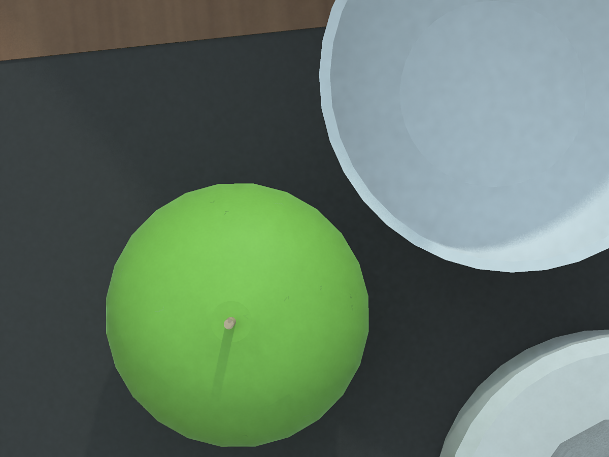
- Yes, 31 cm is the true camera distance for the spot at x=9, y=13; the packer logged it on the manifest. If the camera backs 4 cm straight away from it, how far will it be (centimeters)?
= 35
